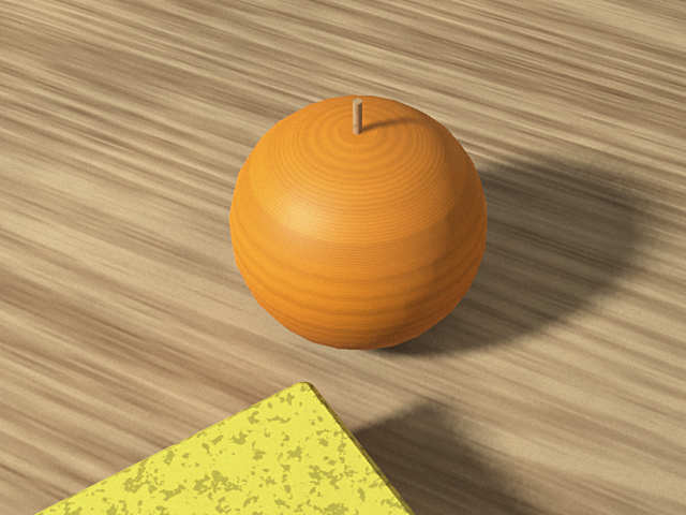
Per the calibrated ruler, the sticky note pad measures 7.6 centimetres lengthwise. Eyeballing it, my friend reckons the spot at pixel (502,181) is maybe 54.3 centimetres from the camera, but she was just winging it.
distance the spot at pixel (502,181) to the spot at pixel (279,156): 10.8 centimetres
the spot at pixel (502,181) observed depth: 41.4 centimetres
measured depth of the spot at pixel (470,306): 37.6 centimetres
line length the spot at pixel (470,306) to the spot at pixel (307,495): 10.4 centimetres
